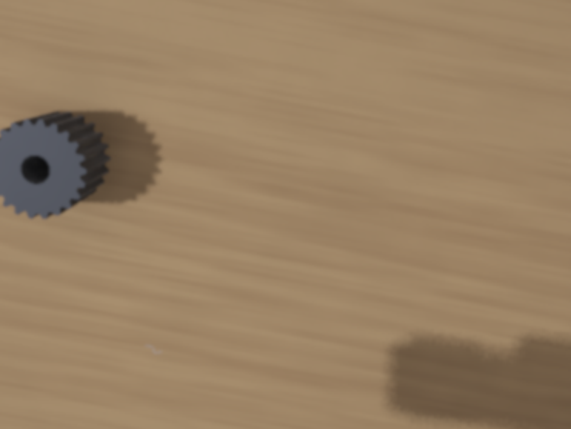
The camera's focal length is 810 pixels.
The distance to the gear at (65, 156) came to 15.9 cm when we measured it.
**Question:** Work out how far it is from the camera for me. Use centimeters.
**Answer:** 15.9 cm

